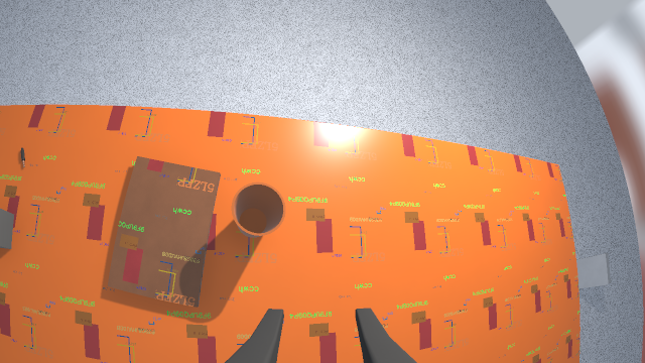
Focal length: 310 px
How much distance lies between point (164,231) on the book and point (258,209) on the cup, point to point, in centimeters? 14.6
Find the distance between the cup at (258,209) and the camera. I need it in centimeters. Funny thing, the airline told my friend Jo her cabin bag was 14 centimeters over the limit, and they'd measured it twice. 45.8
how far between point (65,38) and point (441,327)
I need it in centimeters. 191.3
